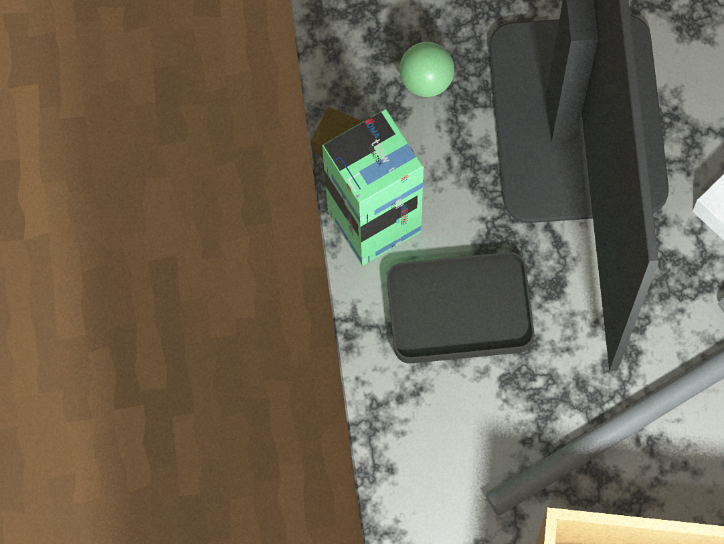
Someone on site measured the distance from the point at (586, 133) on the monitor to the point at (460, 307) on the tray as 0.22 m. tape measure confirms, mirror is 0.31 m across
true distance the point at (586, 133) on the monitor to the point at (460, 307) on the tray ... 0.22 m
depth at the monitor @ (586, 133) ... 2.25 m
